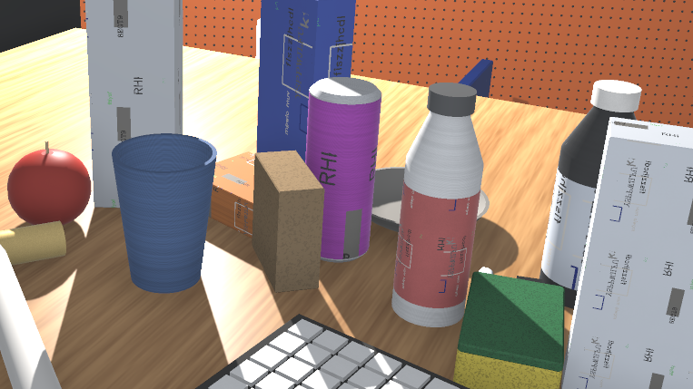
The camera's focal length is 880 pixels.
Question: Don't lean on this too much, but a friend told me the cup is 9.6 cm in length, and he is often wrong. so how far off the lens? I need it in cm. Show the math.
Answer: Physical size ~ 11.5 cm
Endpoints: (164, 133), (164, 293)
Size in pixels = 293 - 133 = 160 px
Depth = focal length * physical size / size in pixels = 880 * 11.5 / 160 = 63.2 cm
